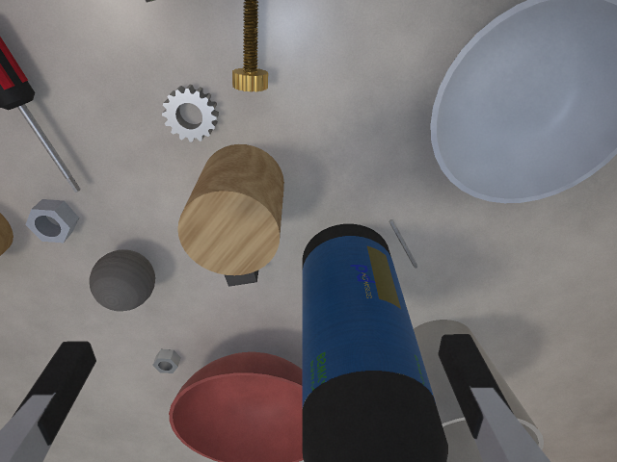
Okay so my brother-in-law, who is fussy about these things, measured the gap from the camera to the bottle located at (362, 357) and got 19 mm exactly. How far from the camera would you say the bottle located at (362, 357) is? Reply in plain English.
That 19 mm doesn't fit this picture. I'd estimate 18.6 cm.
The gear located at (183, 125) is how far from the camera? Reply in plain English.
That's 23.4 cm.
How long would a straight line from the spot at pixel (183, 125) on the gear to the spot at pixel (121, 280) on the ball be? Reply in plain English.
~10.9 cm
